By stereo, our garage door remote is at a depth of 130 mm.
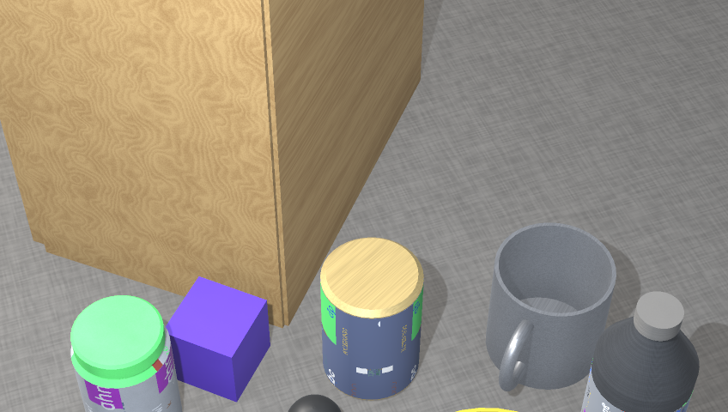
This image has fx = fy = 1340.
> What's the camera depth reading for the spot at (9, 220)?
~1134 mm
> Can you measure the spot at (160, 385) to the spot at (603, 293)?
~337 mm
